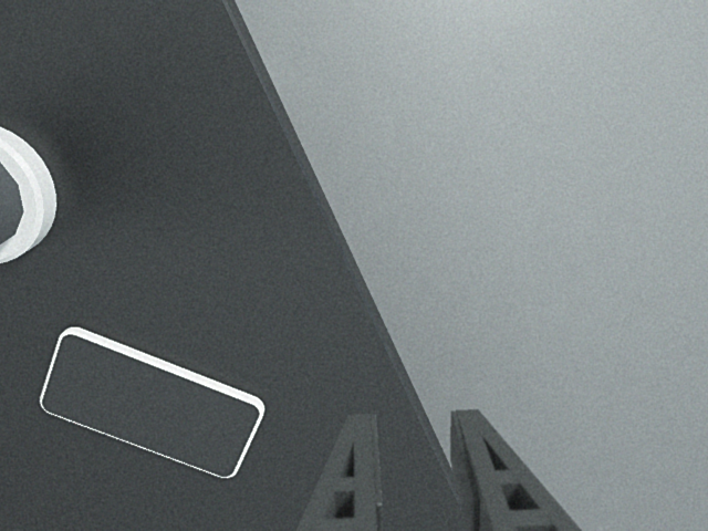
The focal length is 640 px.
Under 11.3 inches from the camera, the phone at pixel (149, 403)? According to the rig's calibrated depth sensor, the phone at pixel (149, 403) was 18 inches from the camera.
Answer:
no
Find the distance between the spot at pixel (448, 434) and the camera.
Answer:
52.8 inches
